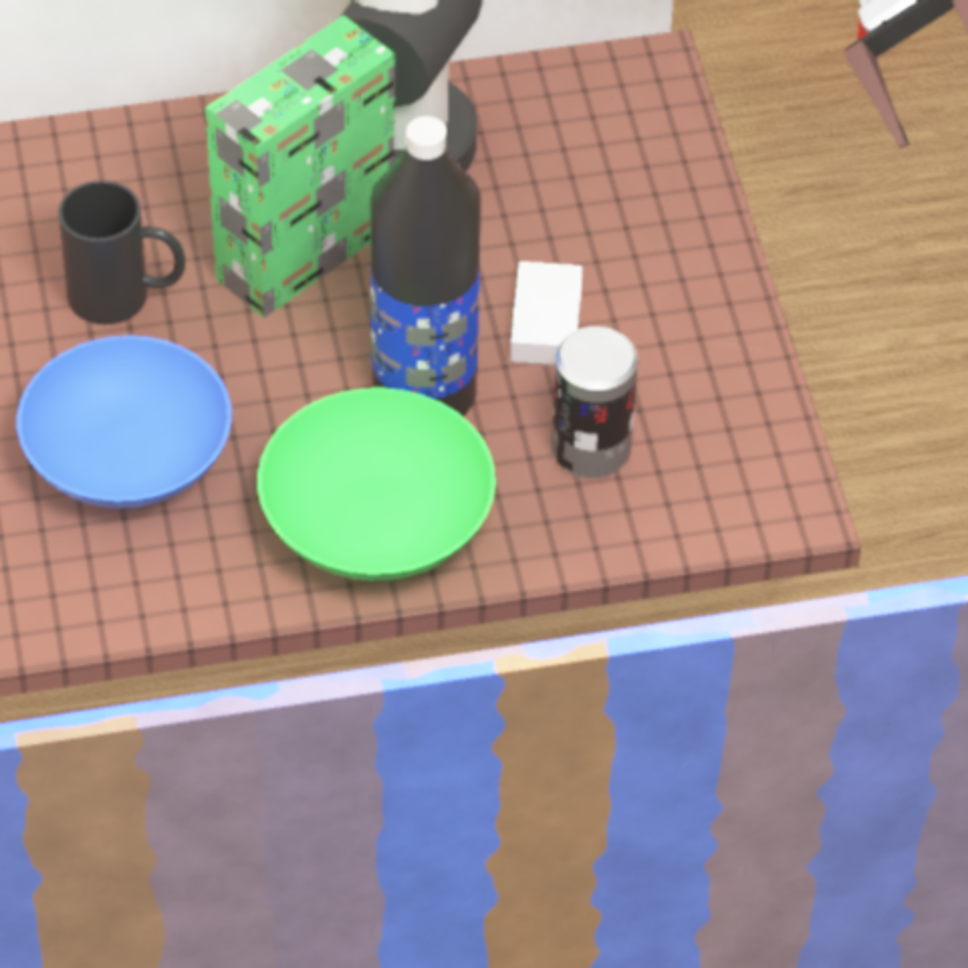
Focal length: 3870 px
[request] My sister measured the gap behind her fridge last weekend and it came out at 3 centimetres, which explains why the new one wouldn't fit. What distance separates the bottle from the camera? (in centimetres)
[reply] I'd estimate 306 centimetres.
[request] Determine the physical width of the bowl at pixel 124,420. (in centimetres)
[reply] Around 17 centimetres across.
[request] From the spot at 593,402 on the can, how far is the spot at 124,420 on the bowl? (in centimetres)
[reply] Just about 40 centimetres.
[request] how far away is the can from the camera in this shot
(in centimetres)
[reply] Roughly 310 centimetres from the viewpoint.
